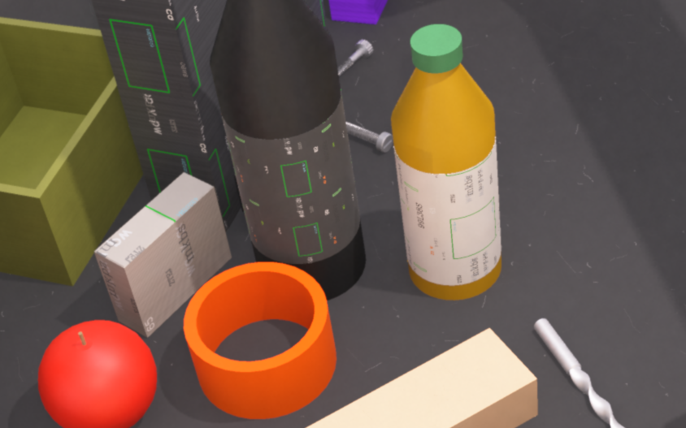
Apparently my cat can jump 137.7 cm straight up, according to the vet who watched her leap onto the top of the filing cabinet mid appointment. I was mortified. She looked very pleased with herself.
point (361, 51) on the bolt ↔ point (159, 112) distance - 23.7 cm
